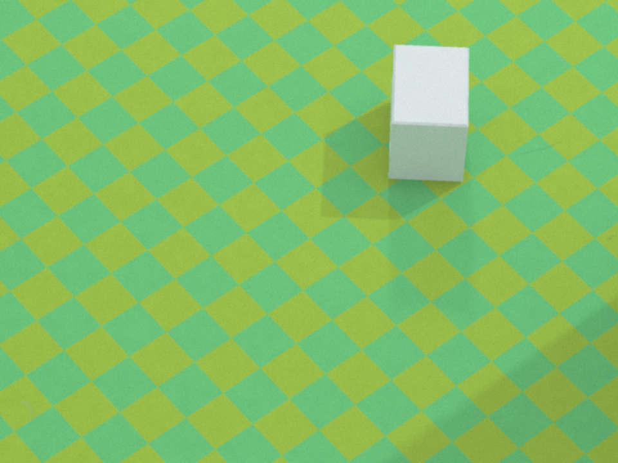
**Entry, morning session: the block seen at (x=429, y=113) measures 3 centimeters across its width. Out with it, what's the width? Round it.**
3 centimeters

